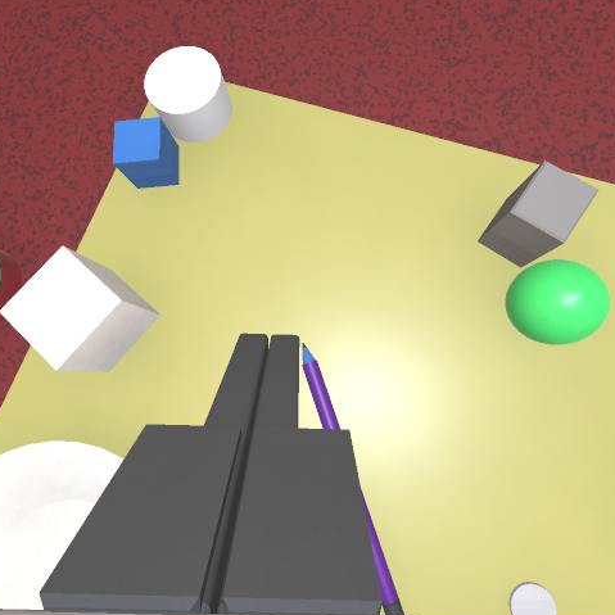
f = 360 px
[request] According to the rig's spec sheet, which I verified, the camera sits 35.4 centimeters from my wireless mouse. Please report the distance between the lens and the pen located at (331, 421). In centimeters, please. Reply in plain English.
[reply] Roughly 18.7 centimeters.
